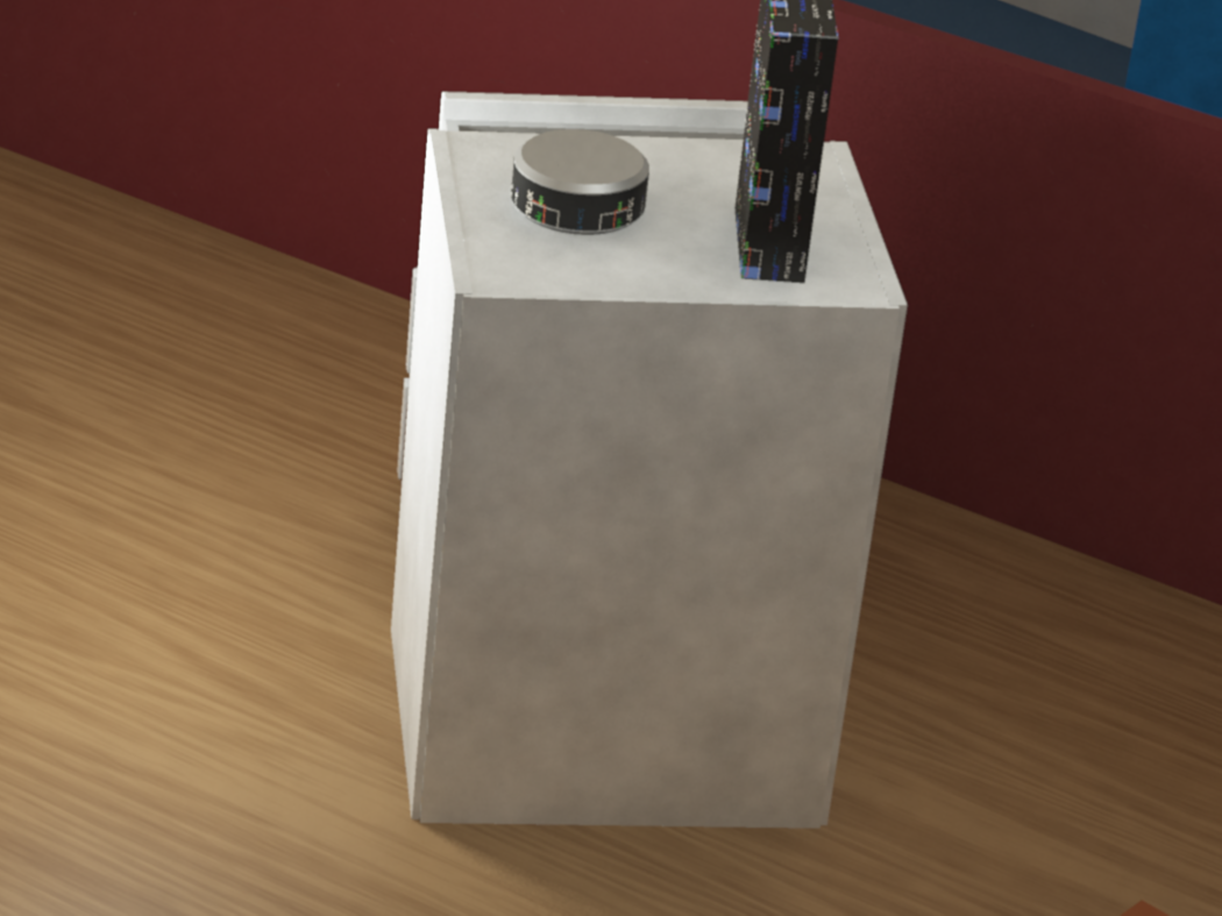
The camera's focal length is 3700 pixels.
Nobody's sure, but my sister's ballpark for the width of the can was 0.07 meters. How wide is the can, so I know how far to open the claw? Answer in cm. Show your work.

Depth ≈ 229.8 cm
Endpoints: (512, 174), (646, 189)
Apparent span = √((646 - 512)² + (189 - 174)²) = 135 px
Actual span = depth × apparent span / focal length = 229.8 × 135 / 3700 = 8.4 cm
